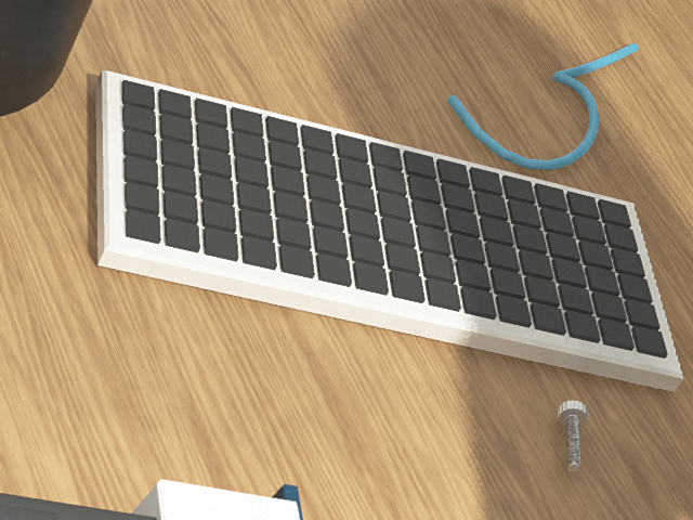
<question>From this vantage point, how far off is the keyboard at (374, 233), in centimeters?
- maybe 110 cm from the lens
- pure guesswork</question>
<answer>The keyboard at (374, 233) sits about 102.6 cm away.</answer>
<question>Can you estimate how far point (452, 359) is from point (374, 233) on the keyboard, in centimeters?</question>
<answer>Estimated: 7.3 cm.</answer>
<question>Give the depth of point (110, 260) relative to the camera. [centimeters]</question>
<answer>It's roughly 95.4 cm from the lens.</answer>
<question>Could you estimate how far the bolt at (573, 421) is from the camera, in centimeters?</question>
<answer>99.5 cm.</answer>
